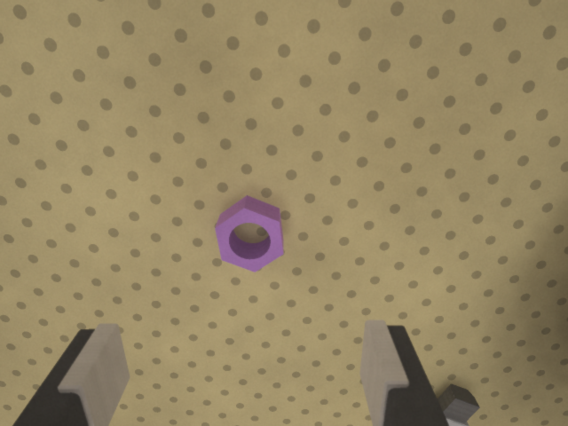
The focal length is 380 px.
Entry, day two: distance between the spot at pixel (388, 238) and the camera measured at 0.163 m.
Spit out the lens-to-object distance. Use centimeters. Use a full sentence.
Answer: The spot at pixel (388, 238) is at a depth of 16.3cm.
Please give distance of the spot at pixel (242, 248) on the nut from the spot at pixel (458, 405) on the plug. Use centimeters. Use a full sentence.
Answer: In the real scene, the spot at pixel (242, 248) on the nut and the spot at pixel (458, 405) on the plug are separated by 13.6cm, point to point.
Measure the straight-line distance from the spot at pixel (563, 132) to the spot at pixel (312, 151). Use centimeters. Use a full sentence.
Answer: The spot at pixel (563, 132) and the spot at pixel (312, 151) are 9.5cm apart.
